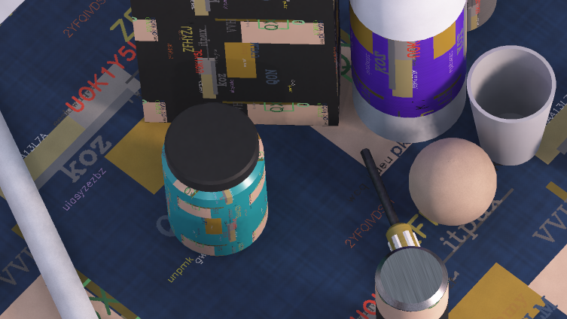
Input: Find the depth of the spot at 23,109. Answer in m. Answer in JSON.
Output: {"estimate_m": 3.47}
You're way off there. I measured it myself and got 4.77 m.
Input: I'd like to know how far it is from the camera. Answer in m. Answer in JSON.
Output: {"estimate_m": 4.77}
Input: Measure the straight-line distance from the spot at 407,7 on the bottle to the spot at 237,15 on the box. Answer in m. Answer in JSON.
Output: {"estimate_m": 0.18}
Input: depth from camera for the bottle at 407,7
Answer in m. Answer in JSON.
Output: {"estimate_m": 4.49}
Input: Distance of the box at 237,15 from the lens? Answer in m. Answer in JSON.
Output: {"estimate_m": 4.55}
